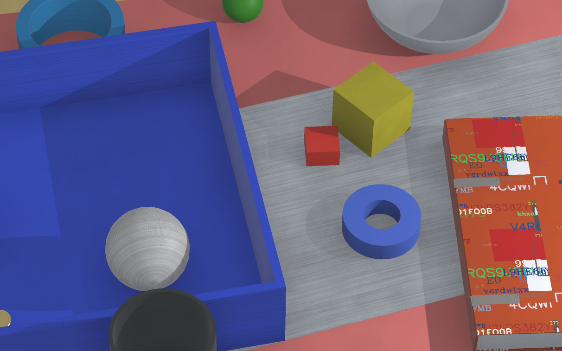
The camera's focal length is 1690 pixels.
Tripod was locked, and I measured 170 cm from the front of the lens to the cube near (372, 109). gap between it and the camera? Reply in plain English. Based on your figure, 170 cm.
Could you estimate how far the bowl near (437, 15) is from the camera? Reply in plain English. The depth is 186 cm.
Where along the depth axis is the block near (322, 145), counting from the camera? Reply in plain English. 172 cm.
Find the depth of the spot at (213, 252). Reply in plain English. That's 165 cm.
